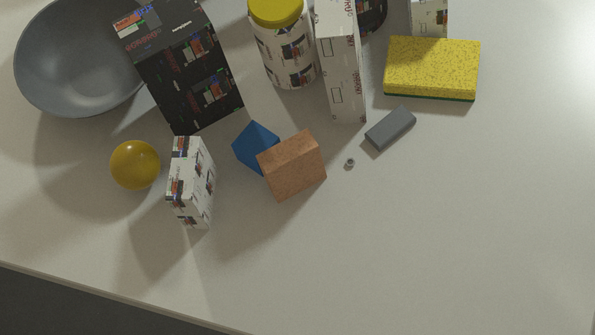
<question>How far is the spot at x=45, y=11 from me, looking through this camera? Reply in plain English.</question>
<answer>1.121 m from the camera.</answer>
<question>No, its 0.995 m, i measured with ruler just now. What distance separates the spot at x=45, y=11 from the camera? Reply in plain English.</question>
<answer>The camera is 0.995 m from the spot at x=45, y=11.</answer>
